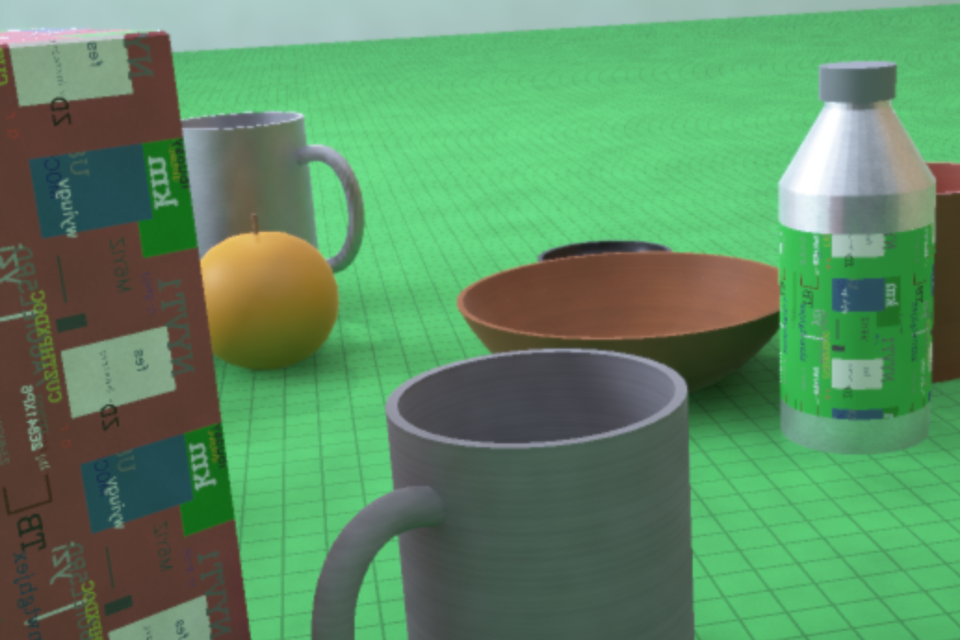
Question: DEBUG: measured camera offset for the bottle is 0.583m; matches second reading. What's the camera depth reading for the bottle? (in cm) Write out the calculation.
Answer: Depth ≈ 58.3 cm (your figure)
There's nothing to calculate: the depth is 58.3 cm.
